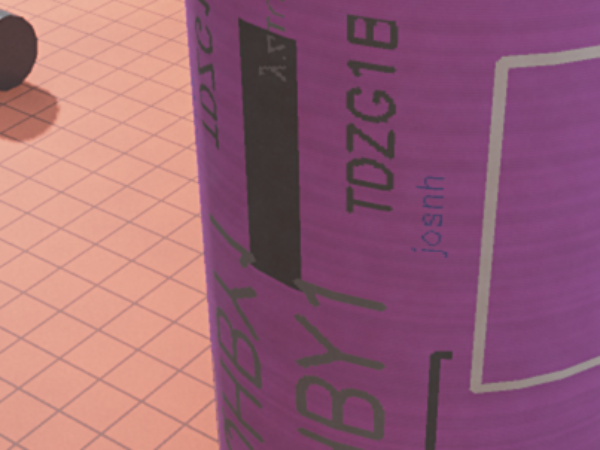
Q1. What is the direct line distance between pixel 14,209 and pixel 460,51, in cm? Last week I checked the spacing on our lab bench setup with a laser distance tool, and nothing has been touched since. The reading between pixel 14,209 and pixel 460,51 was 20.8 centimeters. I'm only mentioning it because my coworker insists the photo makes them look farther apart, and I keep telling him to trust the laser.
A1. 20.8 cm

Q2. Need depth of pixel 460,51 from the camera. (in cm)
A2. 17.1 cm

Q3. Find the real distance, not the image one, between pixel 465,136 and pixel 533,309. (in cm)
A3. 3.4 cm

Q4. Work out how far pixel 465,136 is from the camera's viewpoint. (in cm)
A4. 17.8 cm

